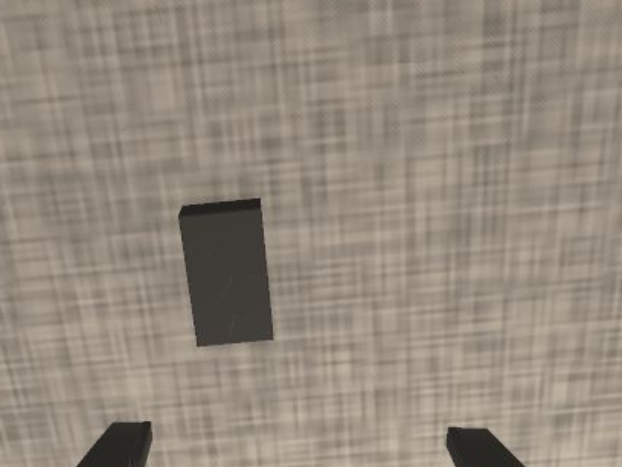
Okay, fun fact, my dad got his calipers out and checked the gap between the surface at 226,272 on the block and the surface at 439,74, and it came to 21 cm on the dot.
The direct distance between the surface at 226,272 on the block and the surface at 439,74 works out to 21 cm.
